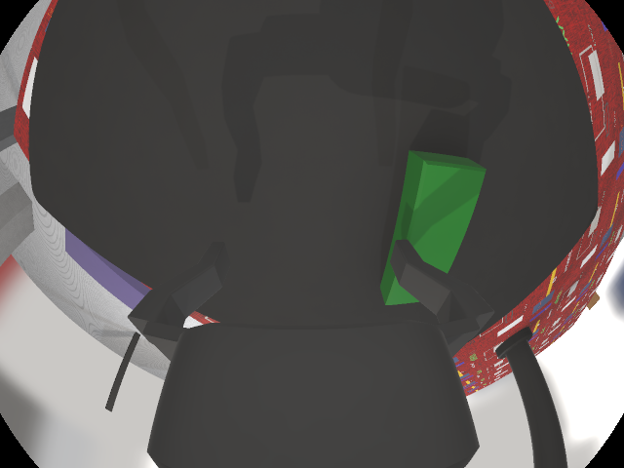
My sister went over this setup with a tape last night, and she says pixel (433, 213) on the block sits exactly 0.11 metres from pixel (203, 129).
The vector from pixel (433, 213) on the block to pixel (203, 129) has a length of 0.11 metres.
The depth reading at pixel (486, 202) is 0.11 metres.
